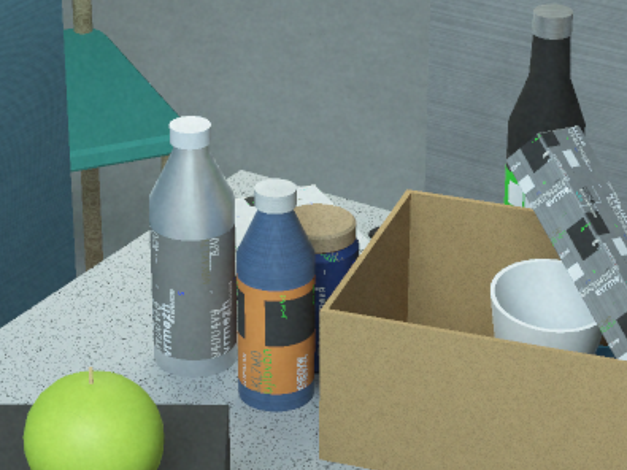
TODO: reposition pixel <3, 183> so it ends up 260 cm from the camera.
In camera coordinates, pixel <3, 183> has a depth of 206 cm.
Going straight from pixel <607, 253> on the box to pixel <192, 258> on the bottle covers 31 cm.
